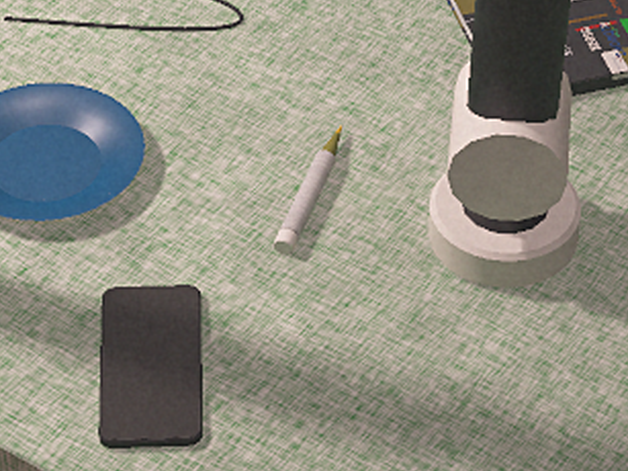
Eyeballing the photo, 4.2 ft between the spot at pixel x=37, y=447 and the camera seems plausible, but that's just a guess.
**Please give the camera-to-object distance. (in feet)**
5.9 ft or so.

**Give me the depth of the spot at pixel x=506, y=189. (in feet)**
6.1 ft from the camera.

